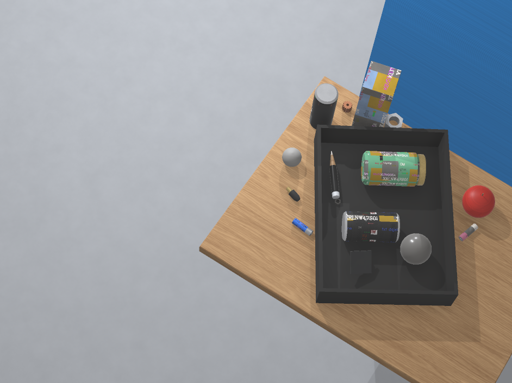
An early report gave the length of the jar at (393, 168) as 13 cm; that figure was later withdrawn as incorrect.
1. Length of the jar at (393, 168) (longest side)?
14 cm
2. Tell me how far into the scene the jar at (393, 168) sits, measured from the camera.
245 cm
